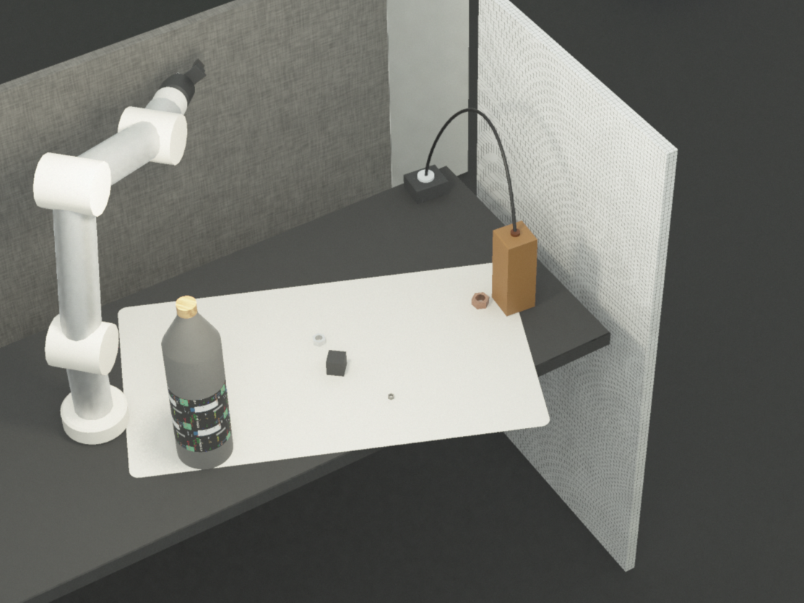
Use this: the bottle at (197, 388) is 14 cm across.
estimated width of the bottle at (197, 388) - 14 cm
